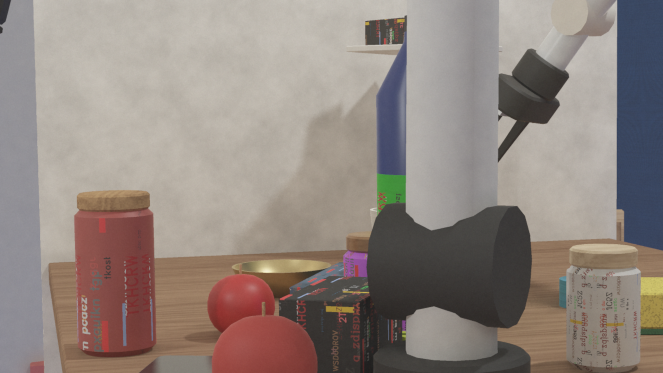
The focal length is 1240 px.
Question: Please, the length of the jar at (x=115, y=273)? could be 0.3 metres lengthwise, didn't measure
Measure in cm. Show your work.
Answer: Distance ~ 111.9 cm
Edges: (113, 190), (117, 357)
Span in pixels = sqrt((117 - 113)**2 + (357 - 190)**2) = 167 px
Actual span = distance * span in pixels / focal length = 111.9 * 167 / 1240 = 15.1 cm
